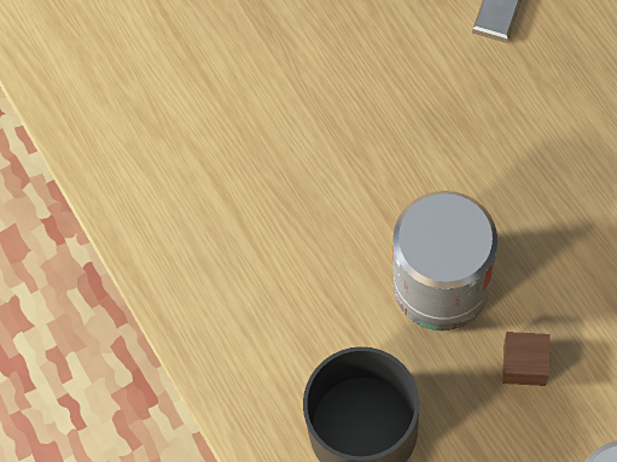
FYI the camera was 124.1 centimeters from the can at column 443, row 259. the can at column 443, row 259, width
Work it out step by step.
Depth ≈ 124.1 cm, as given
Endpoints: (394, 261), (494, 261)
Apparent size = 494 − 394 = 100 px
Focal length ≈ 1530 px
Physical size = depth × apparent size / focal length = 124.1 × 100 / 1530 = 8.1 cm
